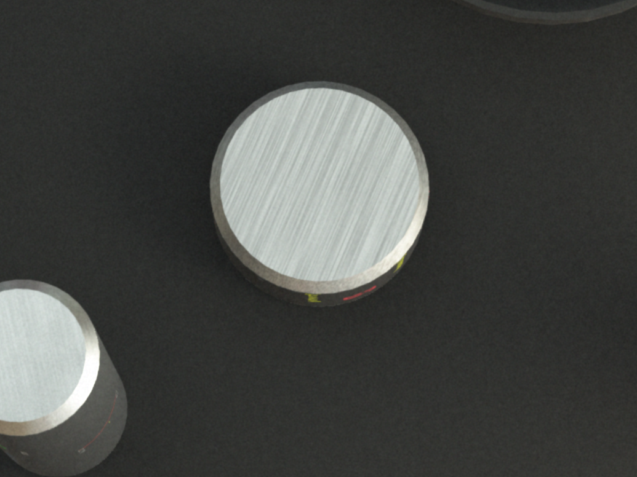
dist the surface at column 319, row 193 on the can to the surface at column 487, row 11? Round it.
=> Approx. 9 centimeters.
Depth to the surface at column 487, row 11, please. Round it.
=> Approx. 83 centimeters.
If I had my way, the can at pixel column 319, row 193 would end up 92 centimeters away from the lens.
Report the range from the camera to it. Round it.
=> Approx. 84 centimeters.
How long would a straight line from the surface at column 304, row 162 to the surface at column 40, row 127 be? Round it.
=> Approx. 11 centimeters.
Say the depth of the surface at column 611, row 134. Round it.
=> Approx. 88 centimeters.
